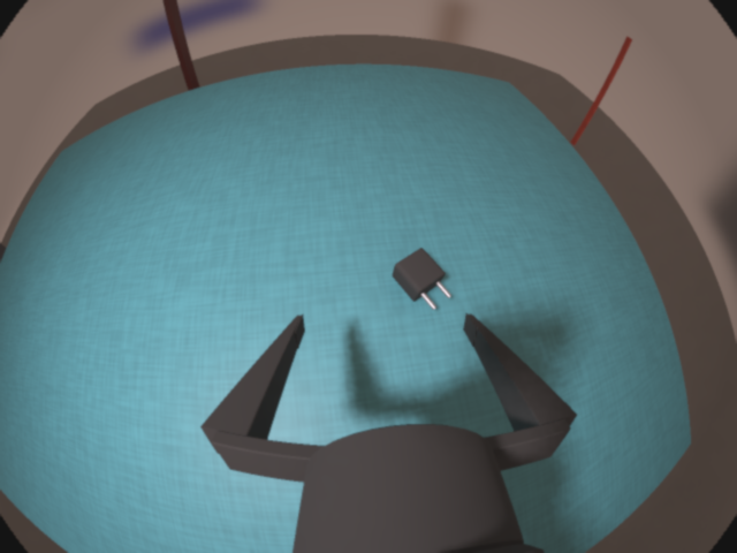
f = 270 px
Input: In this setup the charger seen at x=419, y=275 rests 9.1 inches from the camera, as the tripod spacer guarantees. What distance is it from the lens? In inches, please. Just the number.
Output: 9.1
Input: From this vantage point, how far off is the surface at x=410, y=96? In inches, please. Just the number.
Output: 17.4
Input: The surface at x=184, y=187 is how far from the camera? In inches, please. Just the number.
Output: 12
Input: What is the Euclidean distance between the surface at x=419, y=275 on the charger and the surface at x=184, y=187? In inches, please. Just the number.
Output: 13.1
